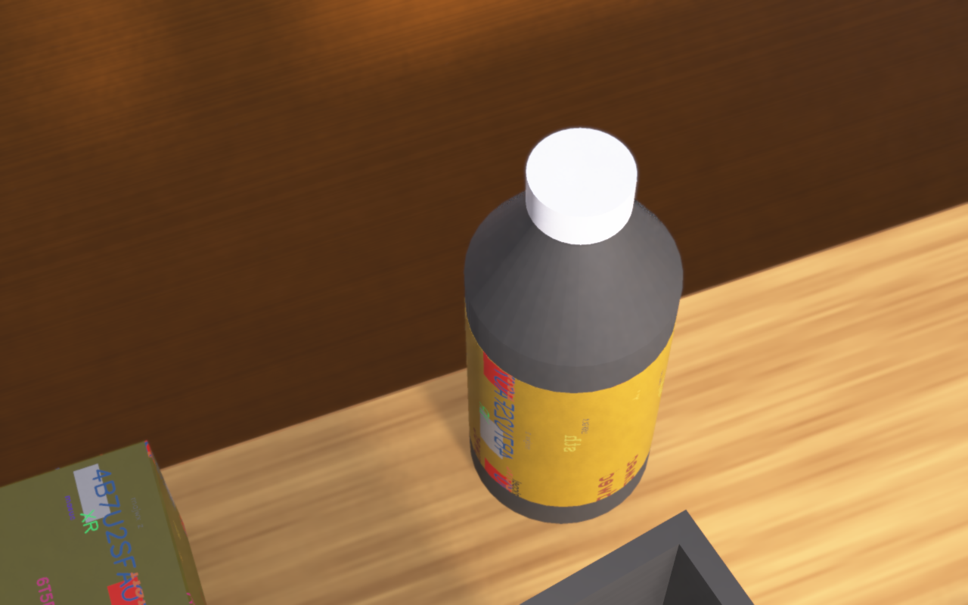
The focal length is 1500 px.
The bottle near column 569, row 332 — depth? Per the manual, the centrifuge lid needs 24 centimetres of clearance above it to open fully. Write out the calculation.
Real size ≈ 6.3 cm
Endpoints: (466, 326), (674, 326)
Size in pixels = 674 − 466 = 208 px
Distance = focal length × real size ÷ size in pixels = 1500 × 6.3 ÷ 208 = 45.4 cm
